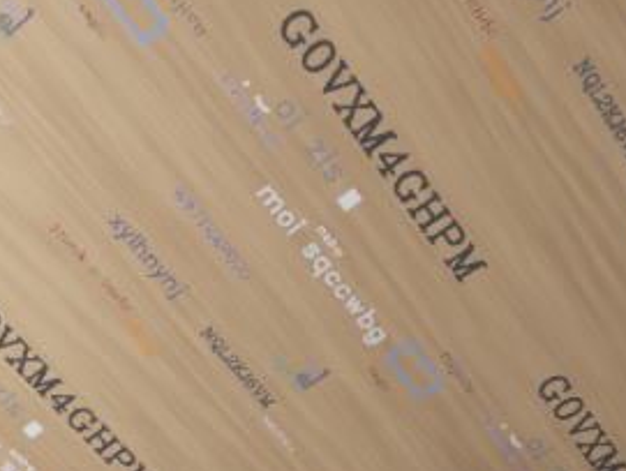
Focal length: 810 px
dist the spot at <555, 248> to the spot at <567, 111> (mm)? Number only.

45

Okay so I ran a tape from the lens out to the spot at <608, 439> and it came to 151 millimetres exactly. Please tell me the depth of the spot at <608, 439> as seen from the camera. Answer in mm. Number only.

151

